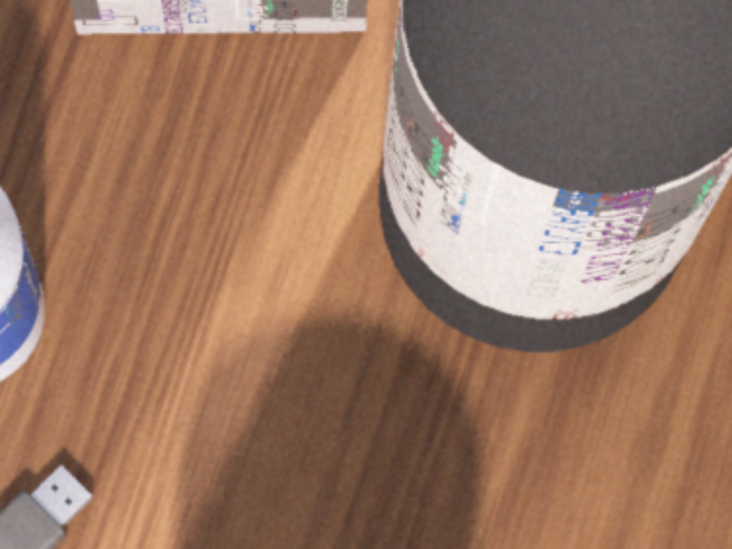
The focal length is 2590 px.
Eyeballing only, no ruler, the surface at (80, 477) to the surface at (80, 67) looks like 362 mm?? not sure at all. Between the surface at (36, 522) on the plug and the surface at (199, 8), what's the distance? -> 149 mm.
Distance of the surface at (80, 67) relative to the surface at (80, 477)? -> 119 mm.
